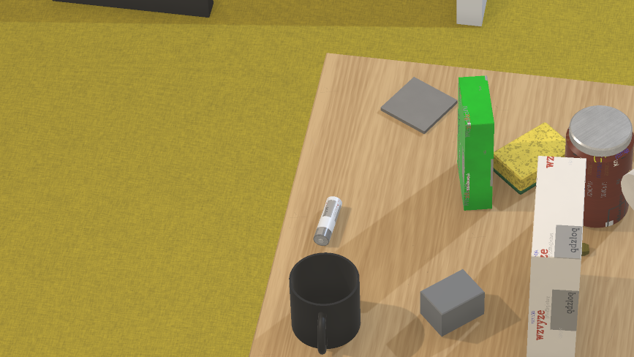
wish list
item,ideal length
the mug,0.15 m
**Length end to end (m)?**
0.12 m

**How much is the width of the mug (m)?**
0.09 m

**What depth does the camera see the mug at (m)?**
3.3 m

